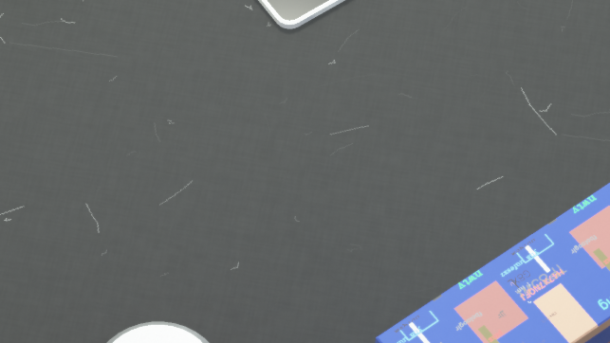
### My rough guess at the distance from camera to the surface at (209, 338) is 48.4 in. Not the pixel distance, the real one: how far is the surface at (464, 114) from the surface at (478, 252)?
3.9 in

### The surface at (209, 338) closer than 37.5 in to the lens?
Nope

